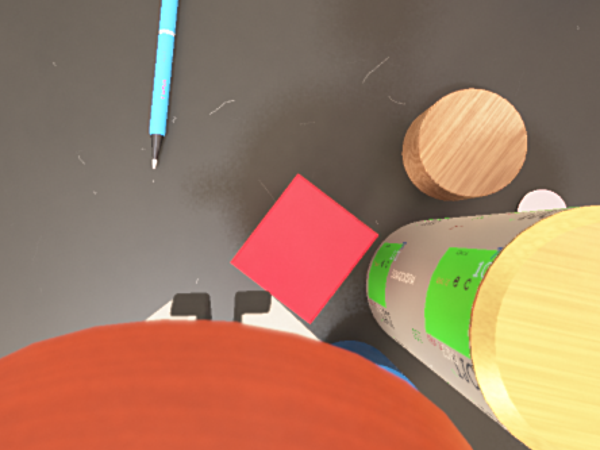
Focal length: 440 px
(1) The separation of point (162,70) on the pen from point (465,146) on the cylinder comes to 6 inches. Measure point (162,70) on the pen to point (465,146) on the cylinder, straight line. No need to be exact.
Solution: 6 inches
